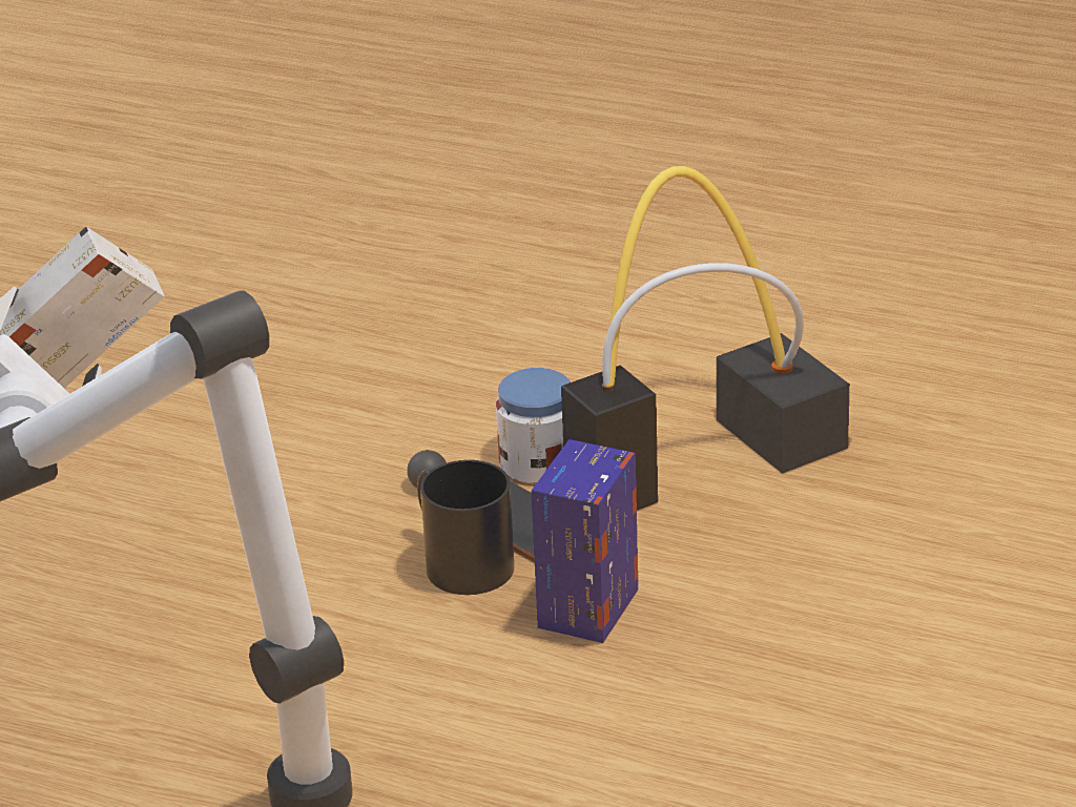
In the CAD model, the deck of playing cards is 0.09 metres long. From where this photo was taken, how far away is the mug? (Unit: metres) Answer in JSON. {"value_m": 2.69}
